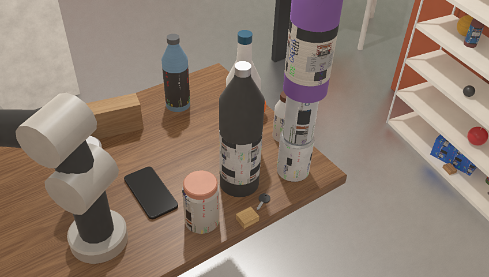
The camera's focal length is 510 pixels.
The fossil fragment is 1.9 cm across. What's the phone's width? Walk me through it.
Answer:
Depth ~ 108.7 cm
Edge pixels: (138, 200), (163, 184)
Size in the image = sqrt((163 - 138)**2 + (200 - 184)**2) = 30 px
True size = depth * size in the image / focal length = 108.7 * 30 / 510 = 6.4 cm
